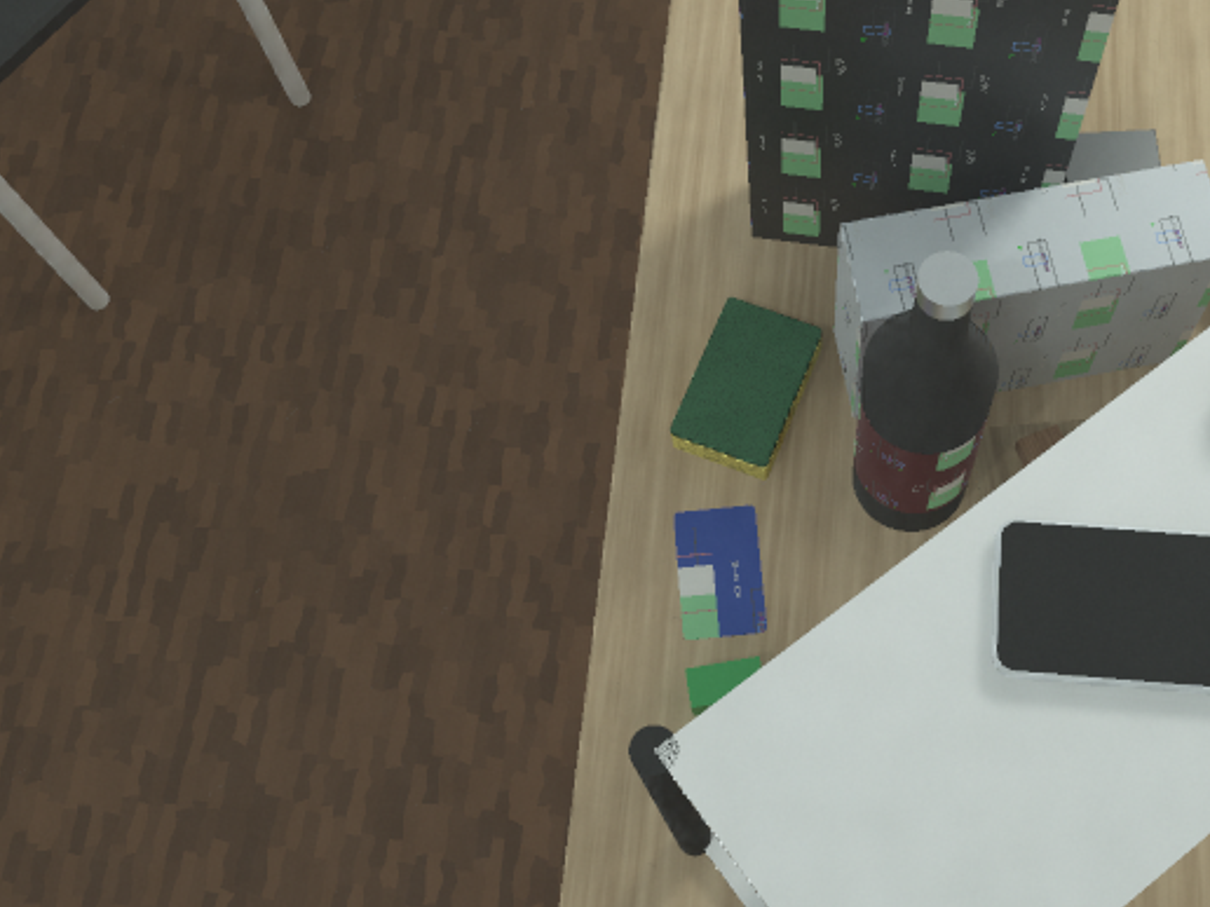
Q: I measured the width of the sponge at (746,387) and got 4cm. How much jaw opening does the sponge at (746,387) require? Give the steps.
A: True span ≈ 4.0 cm (as stated)
So the width is 4.0 cm.
